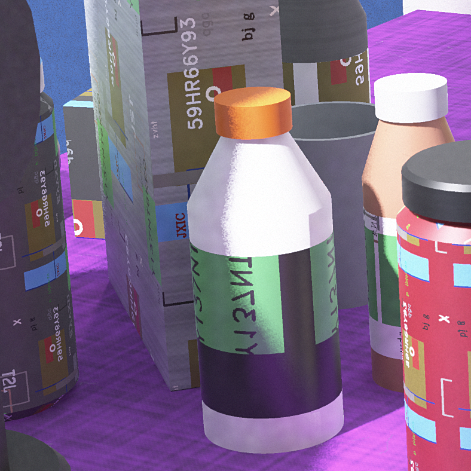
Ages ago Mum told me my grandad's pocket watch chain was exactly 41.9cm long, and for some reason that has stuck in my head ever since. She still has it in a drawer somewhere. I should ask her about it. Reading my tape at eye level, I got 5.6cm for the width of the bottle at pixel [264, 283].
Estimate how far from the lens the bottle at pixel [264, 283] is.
~89.9cm
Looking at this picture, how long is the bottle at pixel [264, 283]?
~14.3cm
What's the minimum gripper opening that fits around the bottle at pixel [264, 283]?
5.6cm
